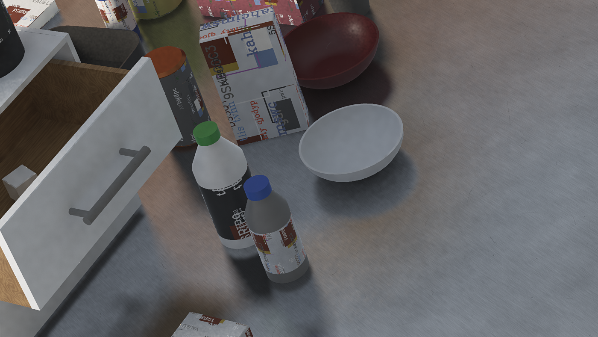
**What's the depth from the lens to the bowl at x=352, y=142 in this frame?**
Roughly 7.7 feet.

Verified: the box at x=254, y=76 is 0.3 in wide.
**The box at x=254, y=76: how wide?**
That 0.3 in doesn't fit this picture. I'd estimate 0.3 feet.

